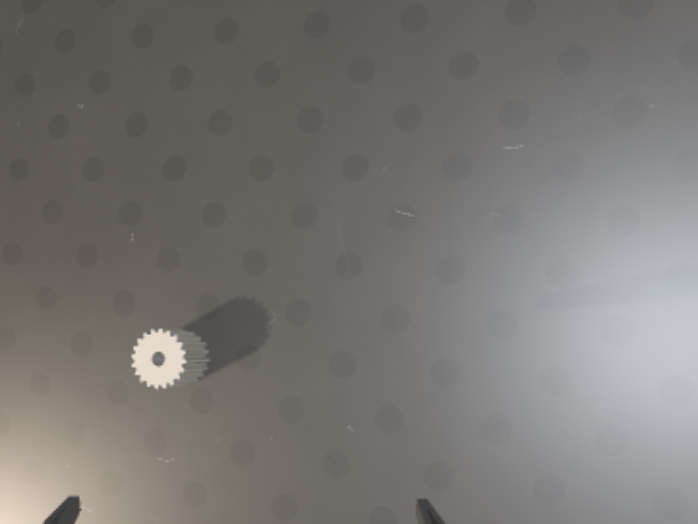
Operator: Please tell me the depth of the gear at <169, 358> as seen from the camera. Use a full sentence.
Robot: The range from the camera to the gear at <169, 358> is 24.2 centimeters.
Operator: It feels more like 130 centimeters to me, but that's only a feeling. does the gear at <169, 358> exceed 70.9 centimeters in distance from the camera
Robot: No.
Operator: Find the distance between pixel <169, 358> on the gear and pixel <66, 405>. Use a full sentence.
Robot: A straight line from pixel <169, 358> on the gear to pixel <66, 405> would be 6.9 centimeters long.
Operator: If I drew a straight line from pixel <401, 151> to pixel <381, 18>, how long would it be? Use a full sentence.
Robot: In the real scene, pixel <401, 151> and pixel <381, 18> are separated by 5.4 centimeters, point to point.
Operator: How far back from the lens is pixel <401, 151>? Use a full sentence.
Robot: The scene depth at pixel <401, 151> is 26.2 centimeters.
